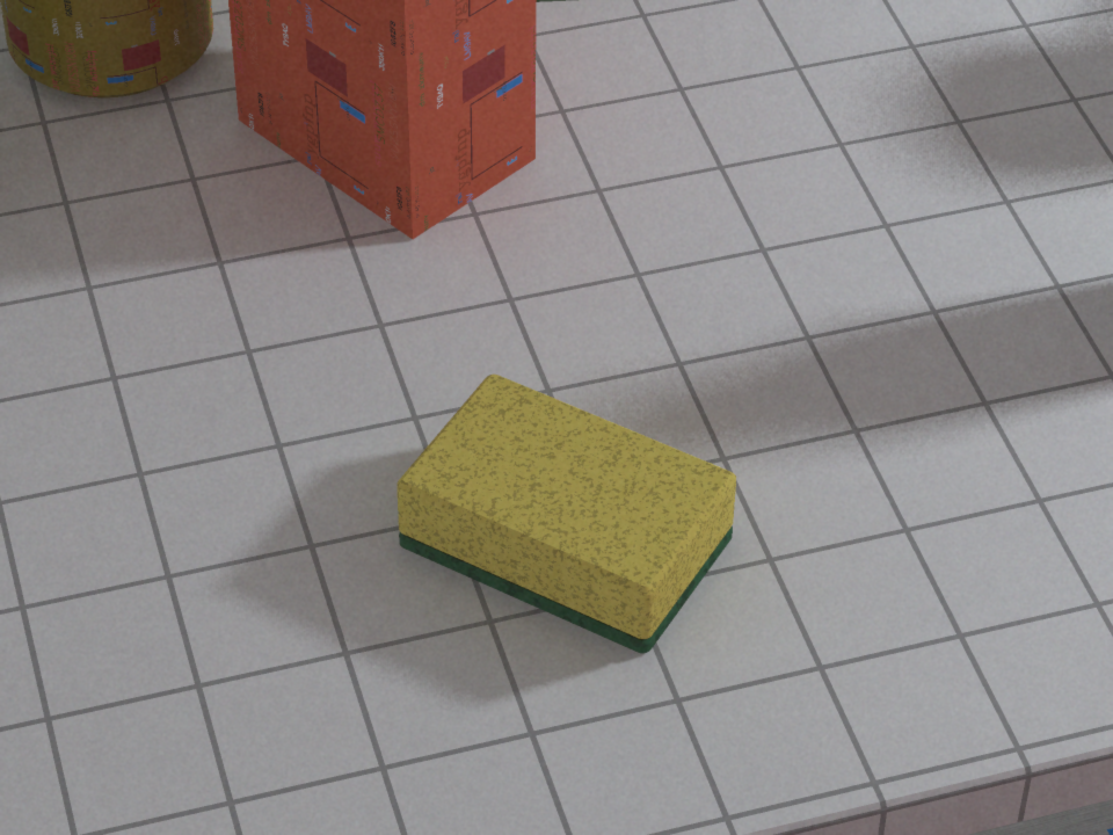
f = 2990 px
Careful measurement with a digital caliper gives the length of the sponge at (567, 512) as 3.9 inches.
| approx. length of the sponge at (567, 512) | 3.9 inches |
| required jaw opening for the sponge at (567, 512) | 2.6 inches |
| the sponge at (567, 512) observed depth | 37.5 inches |
